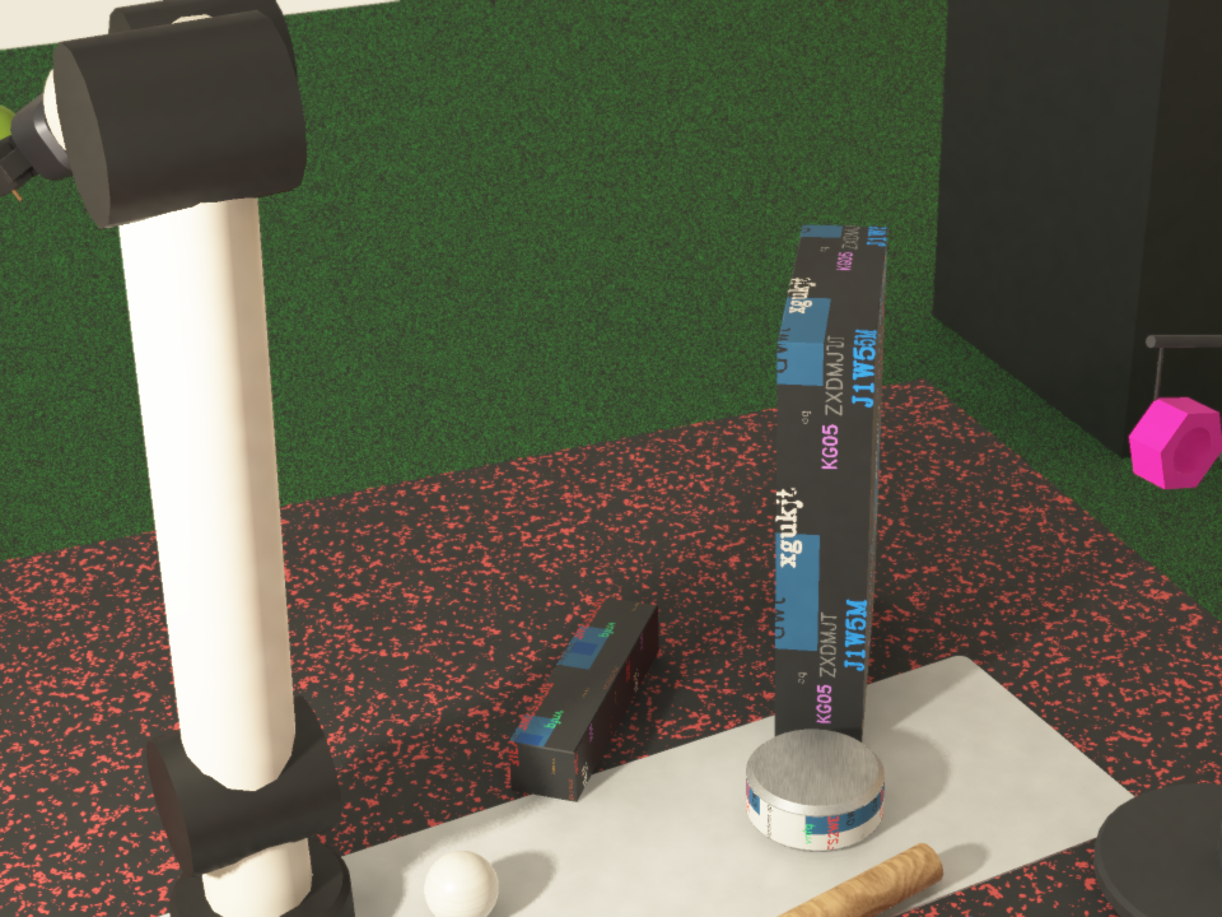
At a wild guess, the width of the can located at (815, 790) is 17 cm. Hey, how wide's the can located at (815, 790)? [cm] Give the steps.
Distance ≈ 114.7 cm
Endpoints: (746, 790), (884, 790)
Size in the image = 884 - 746 = 138 px
Focal length ≈ 1890 px
Physical size = distance · size in the image / focal length = 114.7 · 138 / 1890 = 8.4 cm
